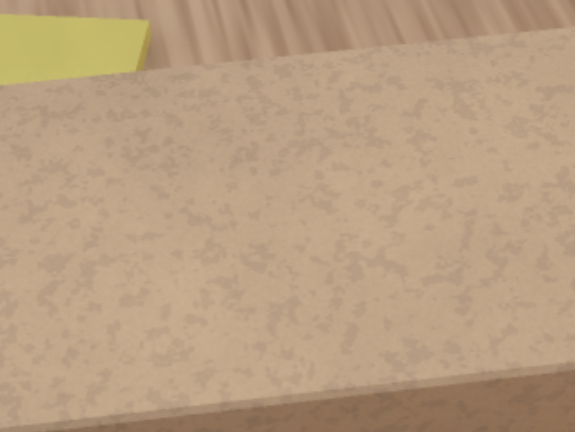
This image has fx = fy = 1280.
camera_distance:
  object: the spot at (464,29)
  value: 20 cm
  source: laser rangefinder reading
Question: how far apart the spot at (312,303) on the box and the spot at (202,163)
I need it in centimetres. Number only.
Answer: 2.3

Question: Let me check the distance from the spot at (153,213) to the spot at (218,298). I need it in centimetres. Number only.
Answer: 1.4

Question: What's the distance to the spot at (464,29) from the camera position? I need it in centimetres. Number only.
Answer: 20

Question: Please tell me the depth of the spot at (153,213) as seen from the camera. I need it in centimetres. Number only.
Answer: 13.6

